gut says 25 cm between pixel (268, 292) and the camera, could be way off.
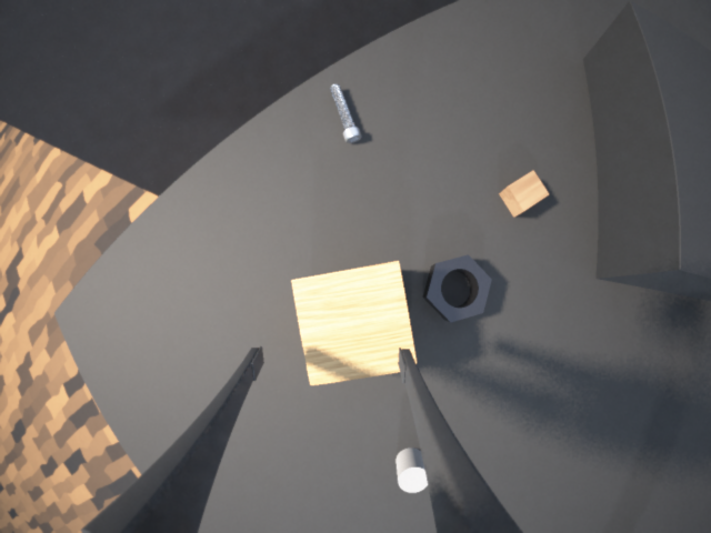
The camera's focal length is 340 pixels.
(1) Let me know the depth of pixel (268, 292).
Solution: 23.6 cm.
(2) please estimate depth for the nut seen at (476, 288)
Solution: 21.3 cm.
